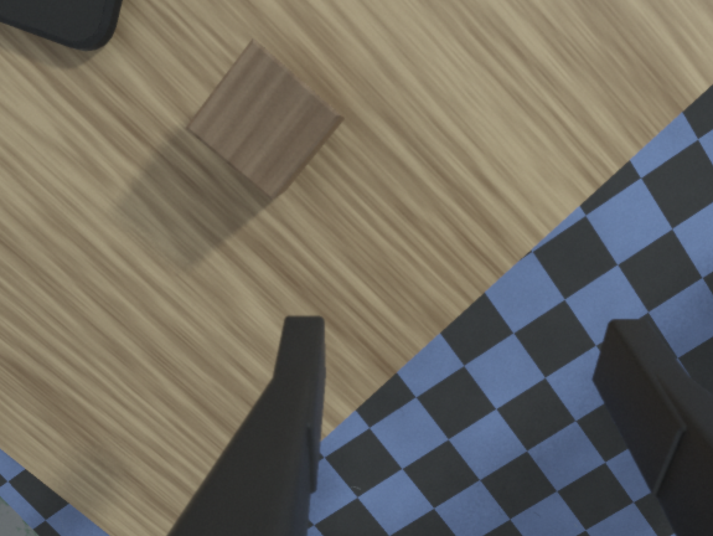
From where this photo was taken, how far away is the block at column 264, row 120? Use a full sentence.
The block at column 264, row 120 sits 15.8 cm from the camera.
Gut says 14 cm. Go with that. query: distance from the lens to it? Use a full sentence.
The camera is separated from the block at column 264, row 120 by 15.8 cm.
